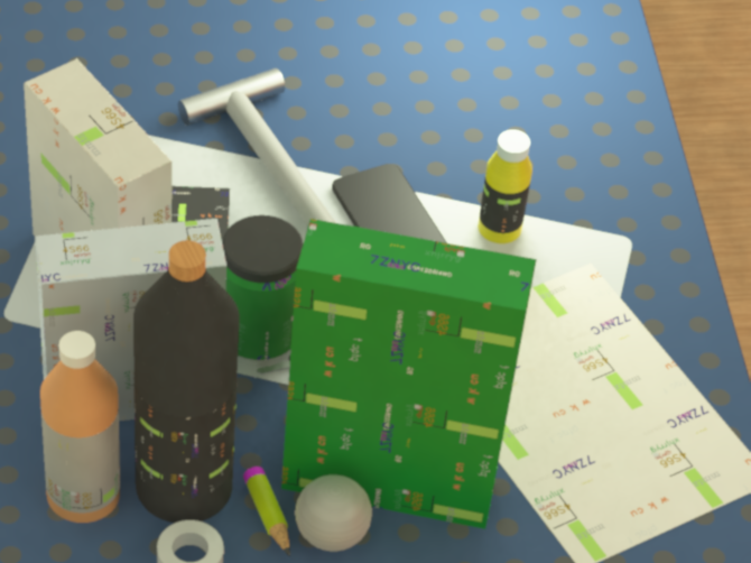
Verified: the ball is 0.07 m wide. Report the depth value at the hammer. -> The hammer sits 2.54 m from the camera.
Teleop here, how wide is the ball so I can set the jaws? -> The ball measures 0.07 m across.
